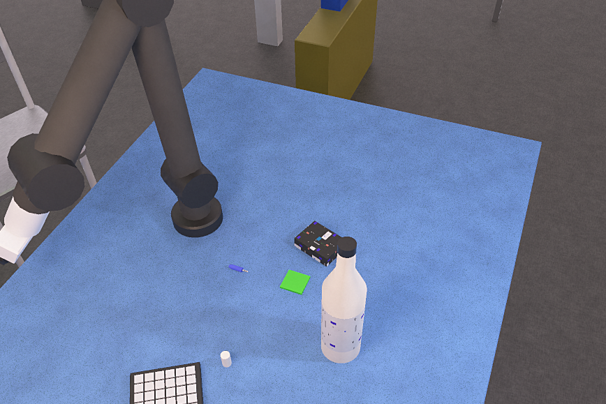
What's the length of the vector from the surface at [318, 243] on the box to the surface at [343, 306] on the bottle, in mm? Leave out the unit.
322
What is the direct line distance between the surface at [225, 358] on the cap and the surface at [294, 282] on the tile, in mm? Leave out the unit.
235
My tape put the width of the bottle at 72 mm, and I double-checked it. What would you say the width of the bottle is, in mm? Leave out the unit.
72
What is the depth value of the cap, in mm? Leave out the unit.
1074
